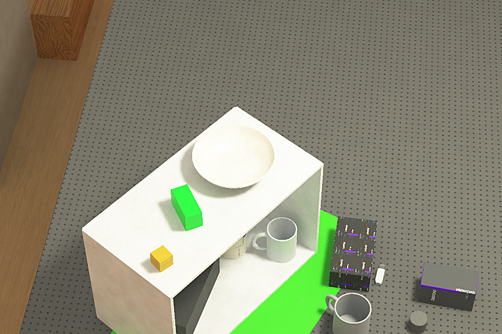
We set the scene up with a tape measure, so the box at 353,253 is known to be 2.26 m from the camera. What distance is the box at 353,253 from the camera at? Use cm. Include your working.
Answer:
Distance from the camera = 226.0 cm (as stated)
So the depth is 226.0 cm.
